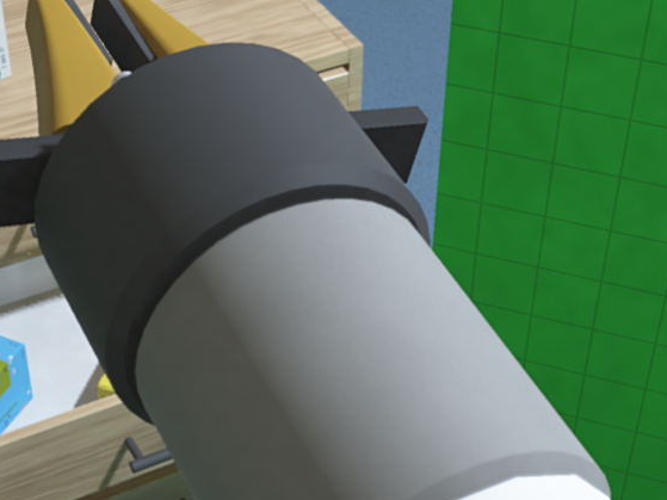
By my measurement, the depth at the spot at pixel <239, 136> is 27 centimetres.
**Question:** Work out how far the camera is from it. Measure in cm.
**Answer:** 27

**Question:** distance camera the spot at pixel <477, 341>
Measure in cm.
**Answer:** 24.8

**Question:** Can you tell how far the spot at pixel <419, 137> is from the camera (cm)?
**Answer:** 33.6

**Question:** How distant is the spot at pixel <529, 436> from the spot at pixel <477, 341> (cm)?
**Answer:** 2.2

